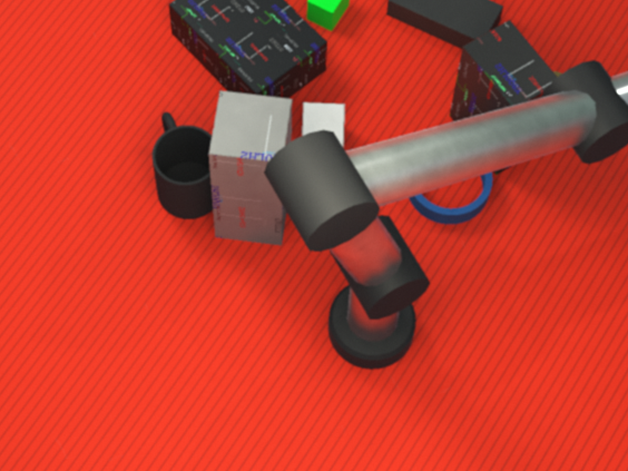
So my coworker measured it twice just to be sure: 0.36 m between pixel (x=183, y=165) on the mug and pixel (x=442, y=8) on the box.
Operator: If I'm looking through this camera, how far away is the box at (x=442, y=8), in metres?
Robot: 1.93
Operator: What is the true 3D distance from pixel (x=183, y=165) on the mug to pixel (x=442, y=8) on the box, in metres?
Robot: 0.36
